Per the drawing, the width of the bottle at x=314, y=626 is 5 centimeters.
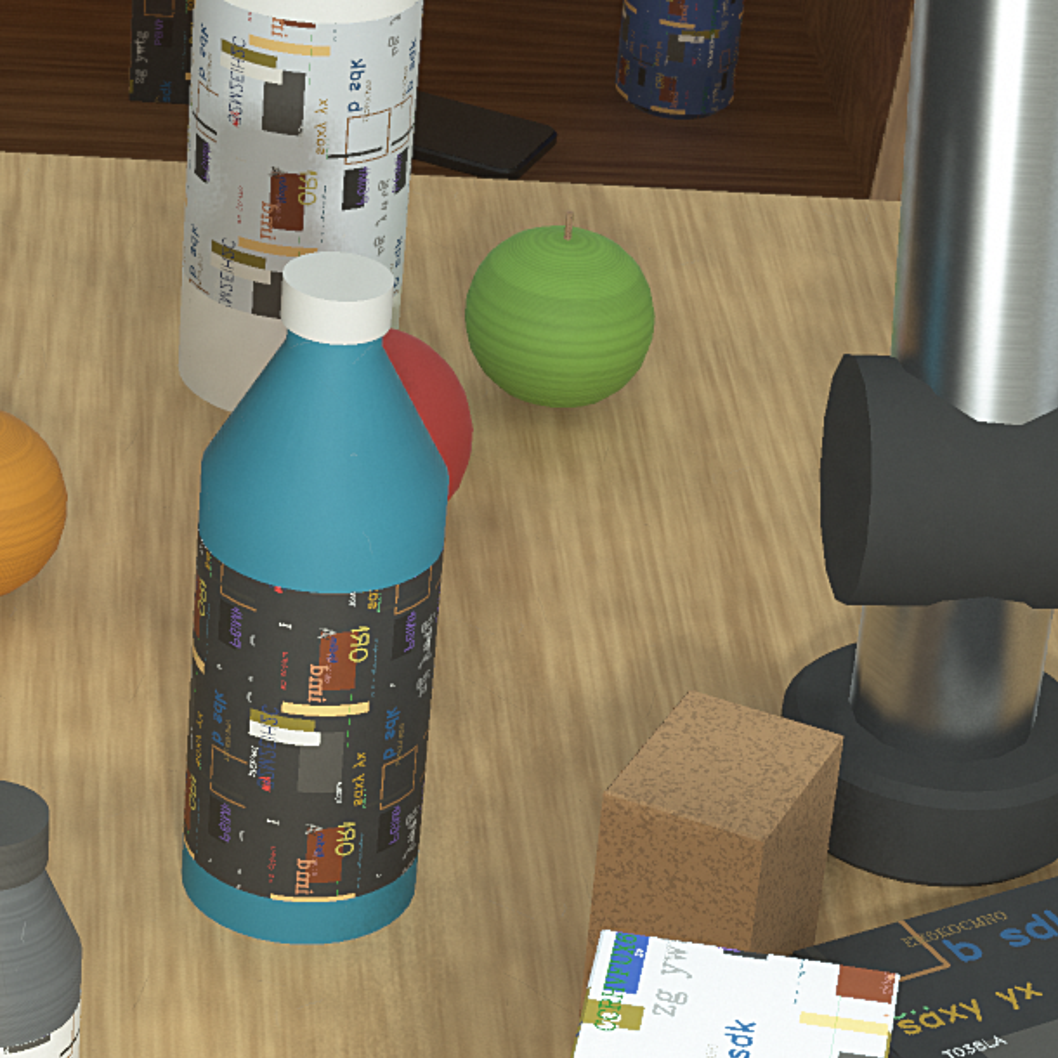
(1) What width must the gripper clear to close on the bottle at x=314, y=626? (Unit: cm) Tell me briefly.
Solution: Based on your figure, 5 centimeters.
